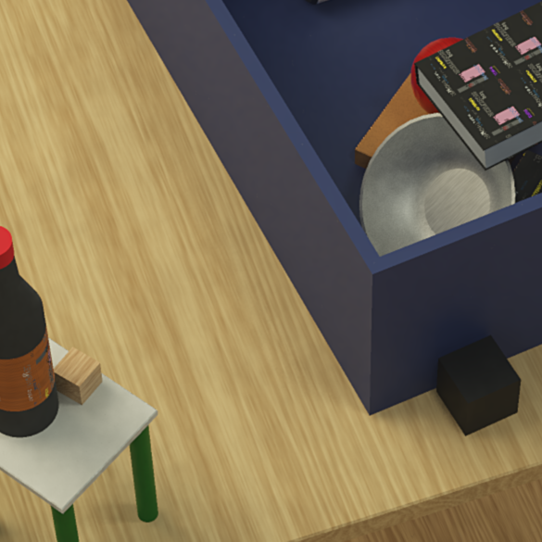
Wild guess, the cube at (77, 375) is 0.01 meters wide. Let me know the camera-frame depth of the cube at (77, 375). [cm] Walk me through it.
Real span ~ 3.7 cm
Edges: (58, 365), (96, 387)
Apparent span = sqrt((96 - 58)**2 + (387 - 365)**2) = 44 px
Focal length ~ 2460 px
Depth = focal length * real span / apparent span = 2460 * 3.7 / 44 = 206.9 cm
